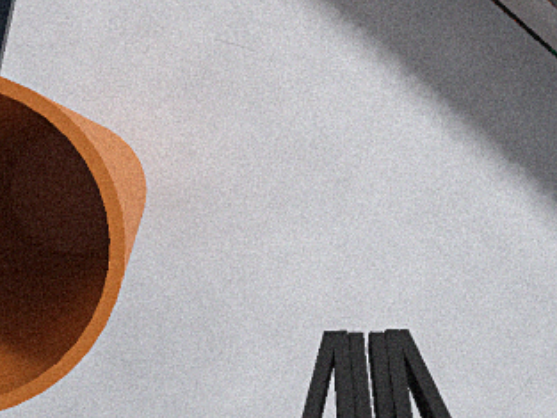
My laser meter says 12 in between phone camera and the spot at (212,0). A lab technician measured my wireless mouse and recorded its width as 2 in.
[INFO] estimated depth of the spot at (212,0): 12 in
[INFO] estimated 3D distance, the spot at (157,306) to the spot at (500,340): 6 in
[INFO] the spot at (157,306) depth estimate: 13 in
